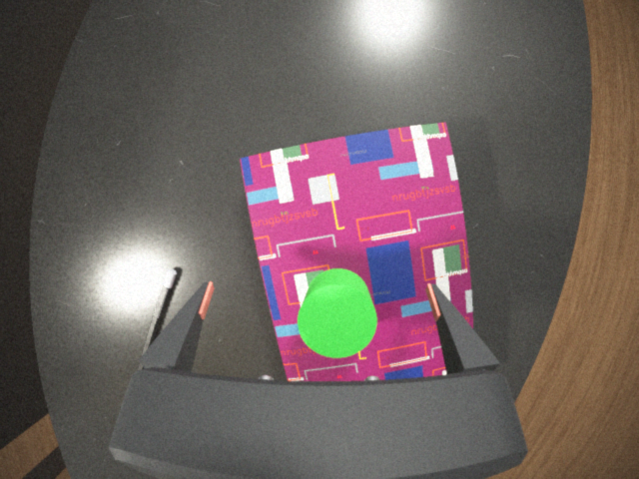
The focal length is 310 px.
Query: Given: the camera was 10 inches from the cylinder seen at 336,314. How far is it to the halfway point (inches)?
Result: 5 inches
